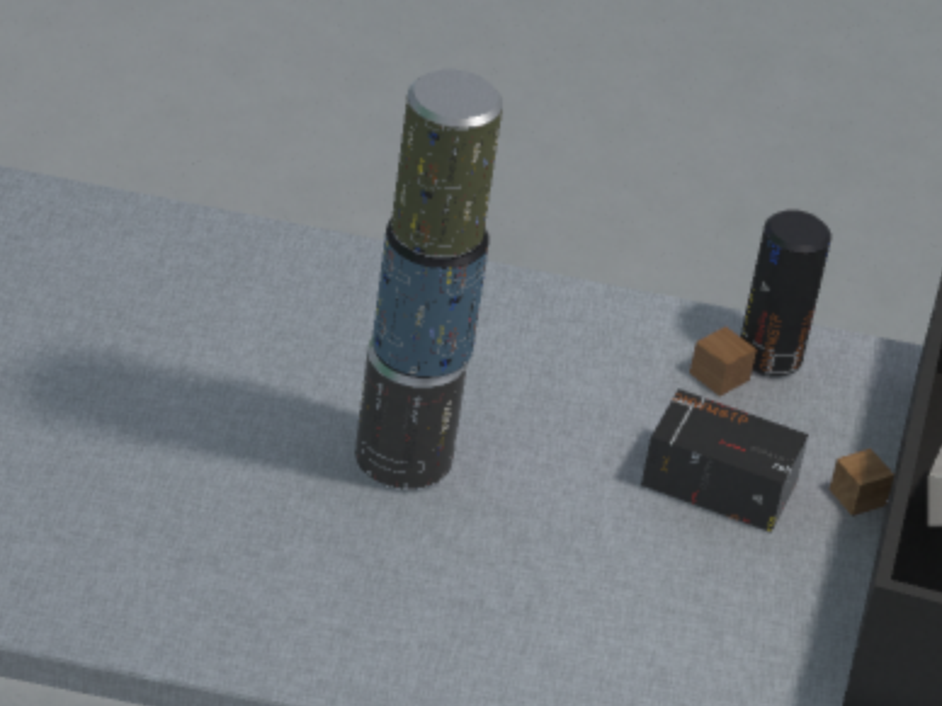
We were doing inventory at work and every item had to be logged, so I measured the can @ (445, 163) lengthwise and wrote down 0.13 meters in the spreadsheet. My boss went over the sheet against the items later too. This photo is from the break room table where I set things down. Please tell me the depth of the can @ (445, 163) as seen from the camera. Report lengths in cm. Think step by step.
Real span ≈ 13.0 cm (from the question)
Edges: (435, 255), (458, 72)
Span in pixels = √((458 − 435)² + (255 − 72)²) = 184 px
Focal length ≈ 3070 px
Distance = focal length × real span / span in pixels = 3070 × 13.0 / 184 = 216.9 cm
